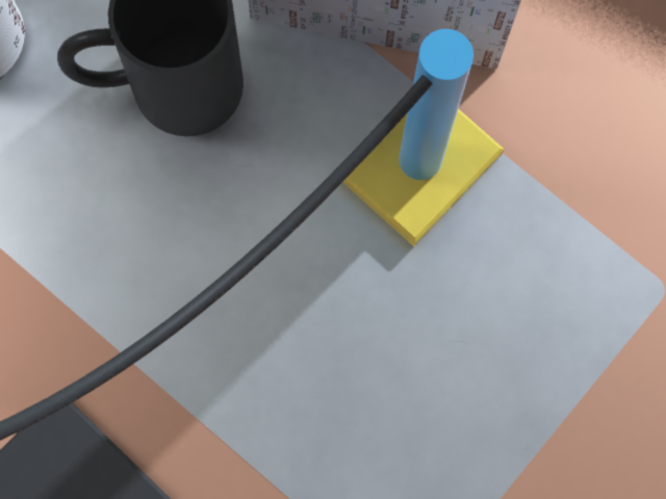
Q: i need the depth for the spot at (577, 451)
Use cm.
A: 86.2 cm
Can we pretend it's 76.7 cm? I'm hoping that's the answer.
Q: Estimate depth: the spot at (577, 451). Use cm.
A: 86.2 cm
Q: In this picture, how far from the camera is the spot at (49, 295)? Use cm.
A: 88 cm
